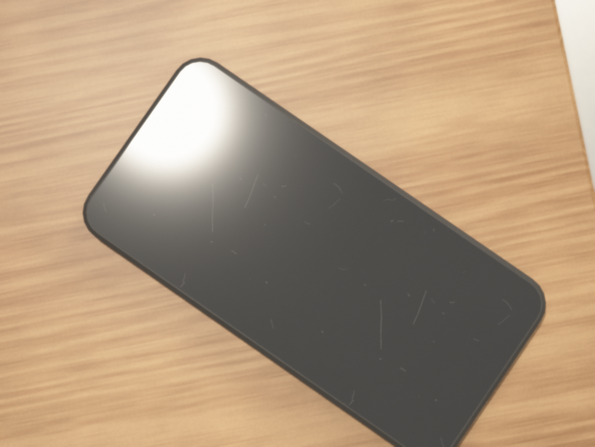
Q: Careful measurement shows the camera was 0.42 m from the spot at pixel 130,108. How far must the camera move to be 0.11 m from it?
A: It works out to 0.31 m.
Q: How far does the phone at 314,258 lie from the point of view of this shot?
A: It's 0.407 m away.
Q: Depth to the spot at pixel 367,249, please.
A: The depth is 0.407 m.
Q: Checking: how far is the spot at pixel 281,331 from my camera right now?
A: The camera is 0.405 m from the spot at pixel 281,331.
